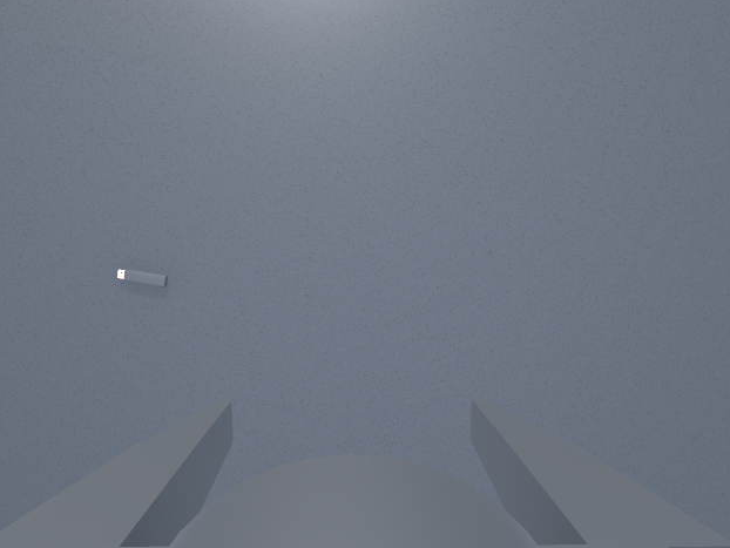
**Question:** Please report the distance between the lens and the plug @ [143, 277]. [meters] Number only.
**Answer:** 0.428

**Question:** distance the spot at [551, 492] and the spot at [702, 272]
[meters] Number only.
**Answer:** 0.442

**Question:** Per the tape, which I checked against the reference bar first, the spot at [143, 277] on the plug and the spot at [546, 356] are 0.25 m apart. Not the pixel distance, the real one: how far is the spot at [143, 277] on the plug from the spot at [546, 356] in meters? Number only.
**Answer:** 0.25

